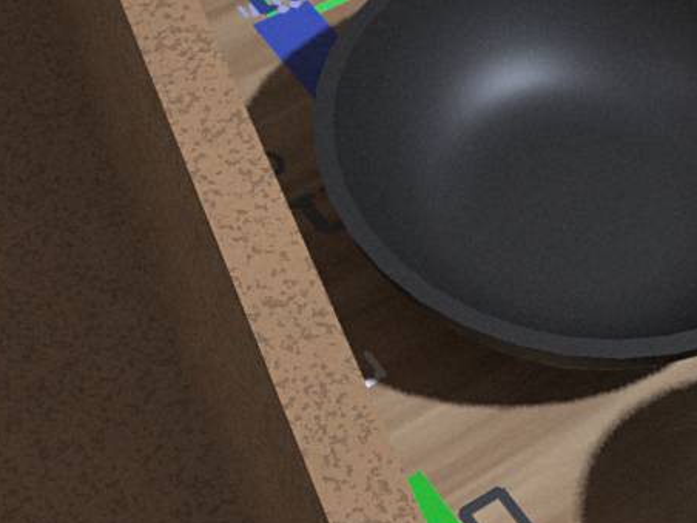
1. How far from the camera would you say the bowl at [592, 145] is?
around 285 mm
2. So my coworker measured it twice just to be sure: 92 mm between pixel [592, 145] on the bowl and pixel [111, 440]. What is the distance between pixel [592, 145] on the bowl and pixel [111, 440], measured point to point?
92 mm
